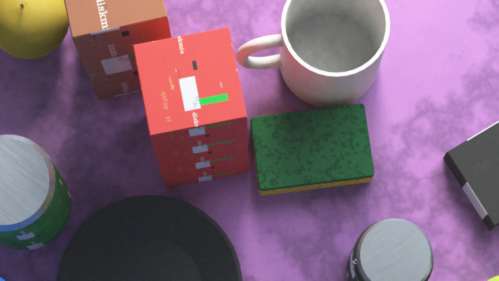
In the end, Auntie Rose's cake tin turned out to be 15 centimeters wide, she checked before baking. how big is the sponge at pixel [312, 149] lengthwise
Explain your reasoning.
Depth ≈ 123.1 cm
Opposite edges: (254, 156), (369, 142)
Apparent size = √((369 - 254)² + (156 - 142)²) = 116 px
Focal length ≈ 1520 px
Physical size = depth · apparent size / focal length = 123.1 · 116 / 1520 = 9.4 cm
